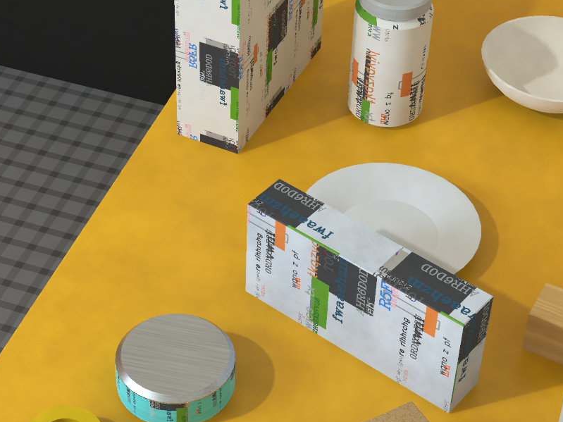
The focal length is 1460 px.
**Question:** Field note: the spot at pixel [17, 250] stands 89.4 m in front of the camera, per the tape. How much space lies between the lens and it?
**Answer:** I think there's been a mix-up: it looks like 89.4in, not 89.4 m.

